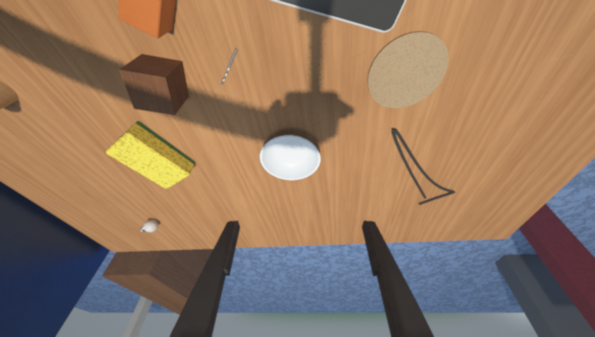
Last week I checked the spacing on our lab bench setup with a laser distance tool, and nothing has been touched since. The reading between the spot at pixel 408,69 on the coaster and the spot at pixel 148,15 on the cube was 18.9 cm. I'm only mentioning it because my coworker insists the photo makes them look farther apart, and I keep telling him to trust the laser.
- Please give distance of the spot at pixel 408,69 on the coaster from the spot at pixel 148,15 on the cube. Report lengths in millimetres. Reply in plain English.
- The segment joining the spot at pixel 408,69 on the coaster and the spot at pixel 148,15 on the cube has a length of 189 mm.
